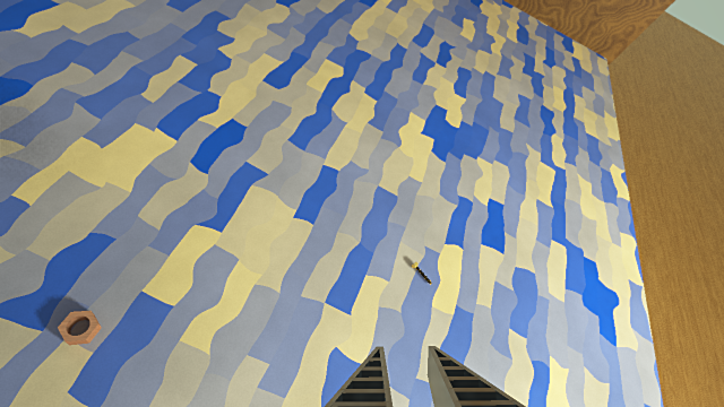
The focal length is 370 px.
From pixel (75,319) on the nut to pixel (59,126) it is 0.149 metres.
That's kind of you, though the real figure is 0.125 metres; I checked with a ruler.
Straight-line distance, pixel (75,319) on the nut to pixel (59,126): 0.125 metres.
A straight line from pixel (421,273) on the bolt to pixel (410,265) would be 0.01 metres long.
